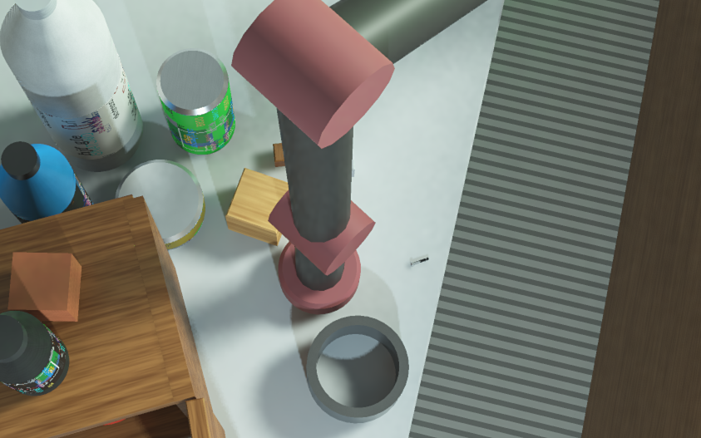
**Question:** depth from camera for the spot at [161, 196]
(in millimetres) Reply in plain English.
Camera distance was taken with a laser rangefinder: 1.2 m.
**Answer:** It's 1200 mm.

